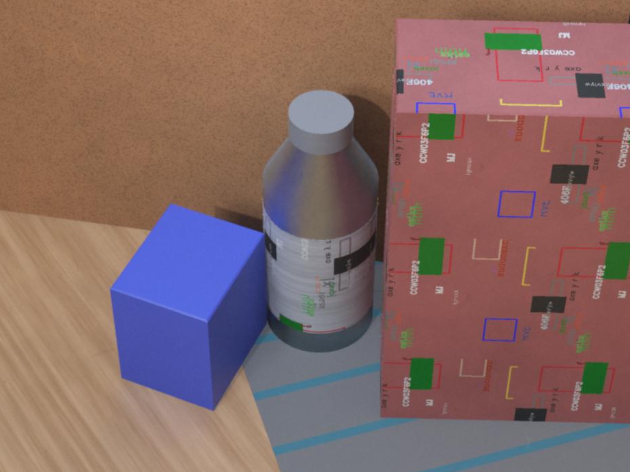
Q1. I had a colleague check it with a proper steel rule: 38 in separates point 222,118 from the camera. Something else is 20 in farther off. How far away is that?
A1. 58 in

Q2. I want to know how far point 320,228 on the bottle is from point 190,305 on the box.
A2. 3.3 in

